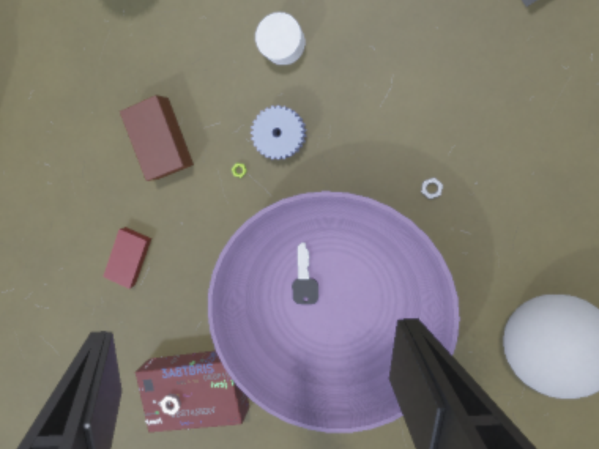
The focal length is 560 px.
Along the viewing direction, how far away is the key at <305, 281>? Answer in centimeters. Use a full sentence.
The key at <305, 281> sits 42.8 cm from the camera.
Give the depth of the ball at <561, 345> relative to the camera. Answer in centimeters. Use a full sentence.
The range from the camera to the ball at <561, 345> is 35.9 cm.
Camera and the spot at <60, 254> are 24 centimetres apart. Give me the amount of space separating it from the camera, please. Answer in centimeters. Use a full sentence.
The distance from the camera to the spot at <60, 254> is 24 cm.
